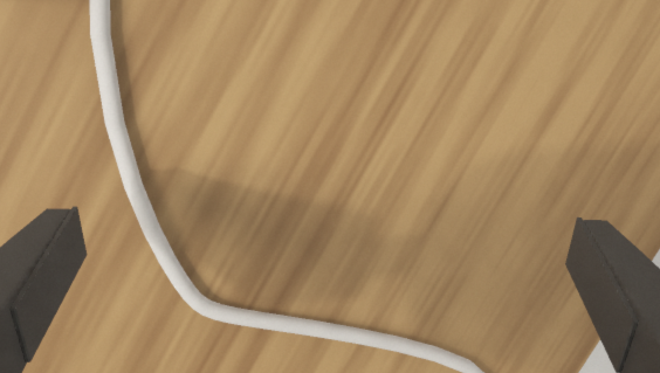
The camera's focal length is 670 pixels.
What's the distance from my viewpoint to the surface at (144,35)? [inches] ~6.1 in.
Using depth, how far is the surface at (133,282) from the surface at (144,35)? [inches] ~2.5 in.
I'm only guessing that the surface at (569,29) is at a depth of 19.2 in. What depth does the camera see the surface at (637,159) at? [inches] ~7.9 in.
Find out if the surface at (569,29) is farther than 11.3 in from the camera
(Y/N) N.
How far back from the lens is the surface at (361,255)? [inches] ~7.4 in.
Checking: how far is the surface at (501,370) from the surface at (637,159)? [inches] ~3.1 in.
